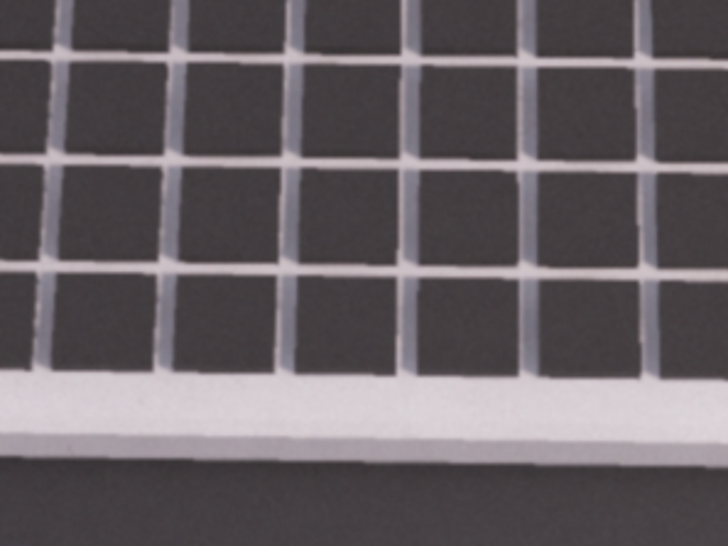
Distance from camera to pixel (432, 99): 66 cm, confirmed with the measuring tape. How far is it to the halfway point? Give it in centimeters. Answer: 33 cm.
